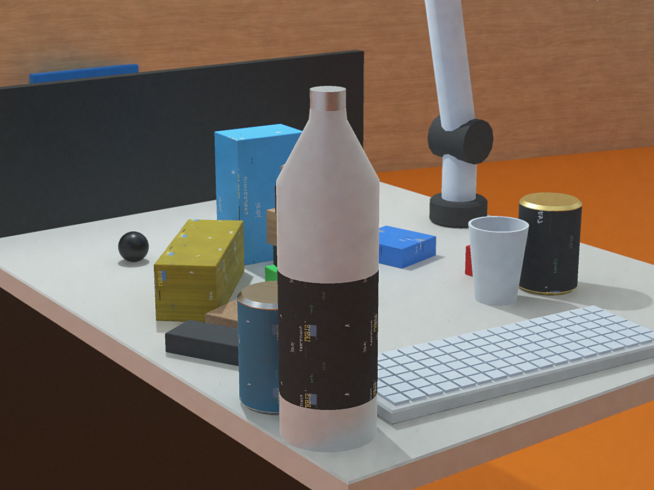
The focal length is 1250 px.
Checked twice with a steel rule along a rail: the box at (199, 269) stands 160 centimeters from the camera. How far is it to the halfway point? 80 centimeters
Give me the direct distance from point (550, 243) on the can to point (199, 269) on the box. about 47.9 centimeters
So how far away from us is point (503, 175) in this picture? about 540.4 centimeters
